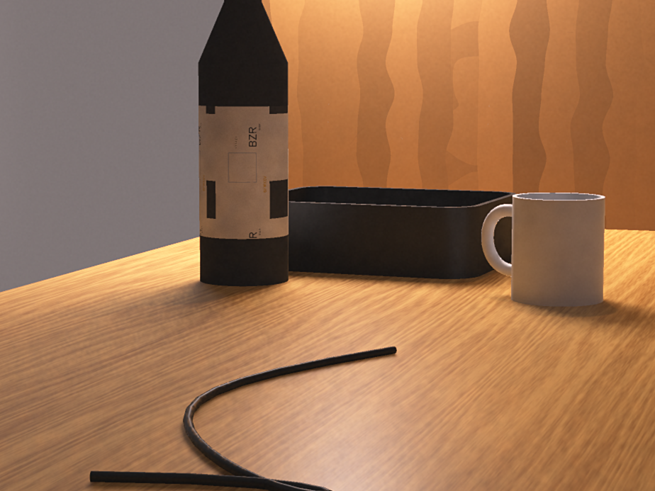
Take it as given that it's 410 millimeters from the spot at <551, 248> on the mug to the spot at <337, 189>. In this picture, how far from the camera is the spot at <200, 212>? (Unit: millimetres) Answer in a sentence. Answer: The camera is separated from the spot at <200, 212> by 1397 millimeters.
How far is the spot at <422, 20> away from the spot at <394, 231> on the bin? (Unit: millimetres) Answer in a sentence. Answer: Measured in 3D, the distance from the spot at <394, 231> on the bin to the spot at <422, 20> is 498 millimeters.
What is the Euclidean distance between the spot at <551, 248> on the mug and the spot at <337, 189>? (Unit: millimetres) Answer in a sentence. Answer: The vector from the spot at <551, 248> on the mug to the spot at <337, 189> has a length of 410 millimeters.
